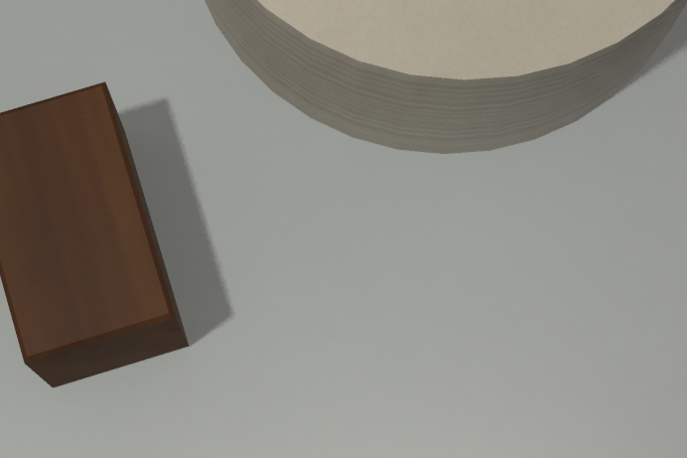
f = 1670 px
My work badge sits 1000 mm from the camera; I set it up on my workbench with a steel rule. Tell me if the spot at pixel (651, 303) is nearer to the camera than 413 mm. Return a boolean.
True
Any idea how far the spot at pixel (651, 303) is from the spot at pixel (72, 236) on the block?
116 mm.
